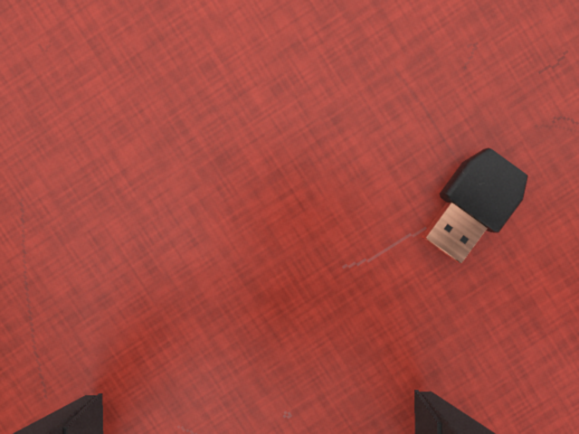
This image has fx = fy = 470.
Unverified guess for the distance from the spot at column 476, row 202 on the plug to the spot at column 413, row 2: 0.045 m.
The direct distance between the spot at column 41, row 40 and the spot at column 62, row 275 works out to 0.066 m.
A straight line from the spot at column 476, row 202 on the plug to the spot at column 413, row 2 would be 0.057 m long.
